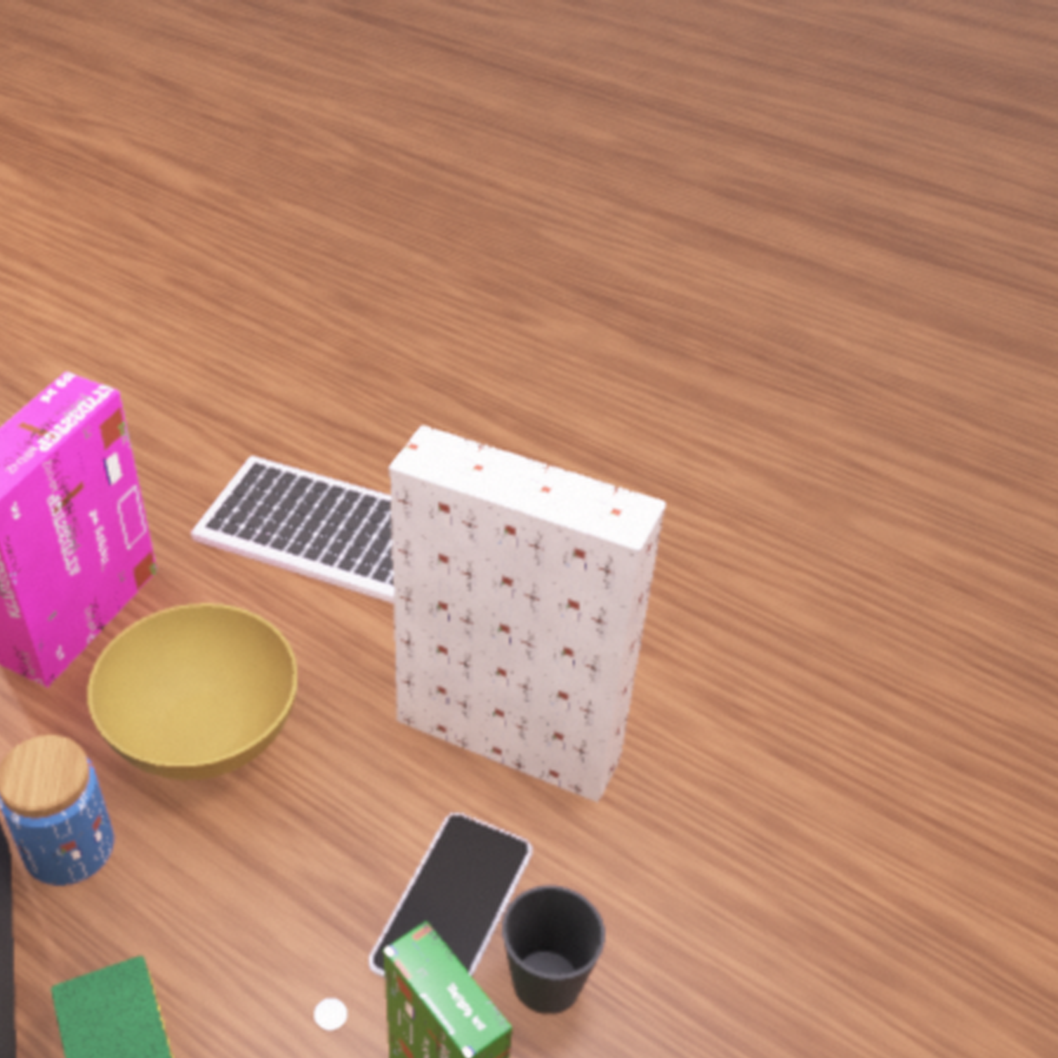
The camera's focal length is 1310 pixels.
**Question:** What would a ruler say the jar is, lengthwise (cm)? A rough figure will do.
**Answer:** 12 cm

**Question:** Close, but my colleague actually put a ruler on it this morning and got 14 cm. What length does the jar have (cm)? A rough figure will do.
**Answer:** 14 cm

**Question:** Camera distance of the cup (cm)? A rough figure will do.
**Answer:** 115 cm

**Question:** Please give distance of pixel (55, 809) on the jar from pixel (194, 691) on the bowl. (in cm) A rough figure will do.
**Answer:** 26 cm

